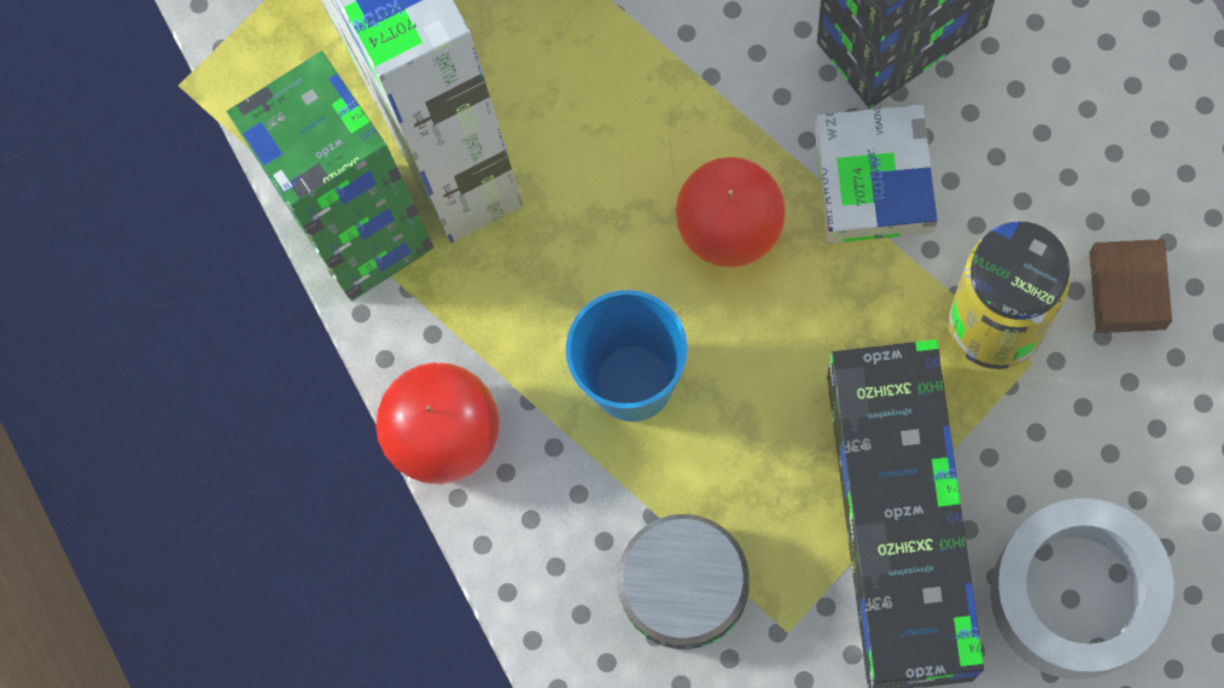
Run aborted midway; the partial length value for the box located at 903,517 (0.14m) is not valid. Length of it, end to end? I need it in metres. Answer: 0.22m
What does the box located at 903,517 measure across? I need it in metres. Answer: 0.07m
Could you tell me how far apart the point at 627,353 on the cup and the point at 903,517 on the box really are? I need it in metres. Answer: 0.23m
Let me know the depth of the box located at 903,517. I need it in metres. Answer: 1.4m
